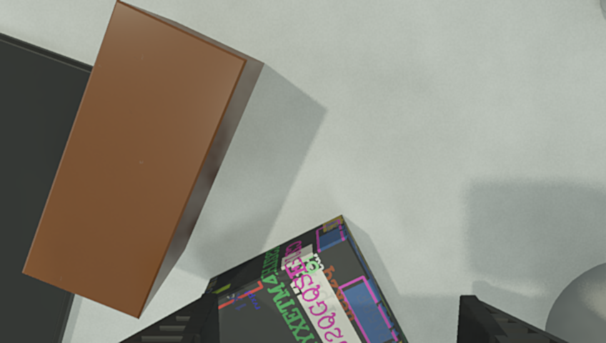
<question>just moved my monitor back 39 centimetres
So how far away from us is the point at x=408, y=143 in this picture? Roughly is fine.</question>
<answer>Around 18 centimetres.</answer>
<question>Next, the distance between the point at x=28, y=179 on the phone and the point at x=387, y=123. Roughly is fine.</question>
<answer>Around 15 centimetres.</answer>
